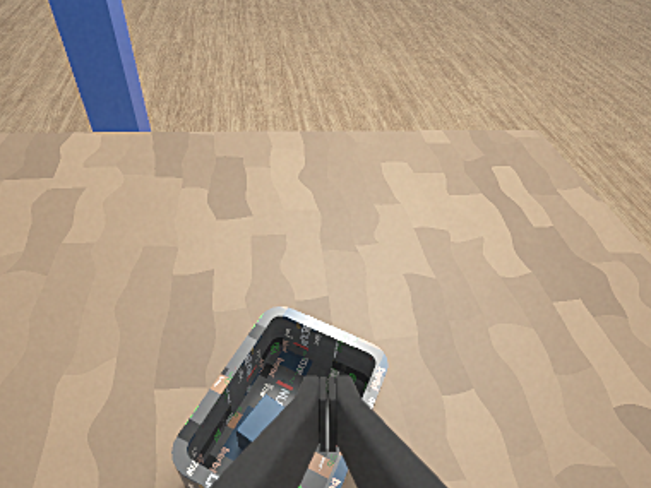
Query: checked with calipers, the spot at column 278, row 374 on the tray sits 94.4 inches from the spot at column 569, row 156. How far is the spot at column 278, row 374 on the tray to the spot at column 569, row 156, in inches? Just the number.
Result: 94.4
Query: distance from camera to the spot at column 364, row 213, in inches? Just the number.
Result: 14.6
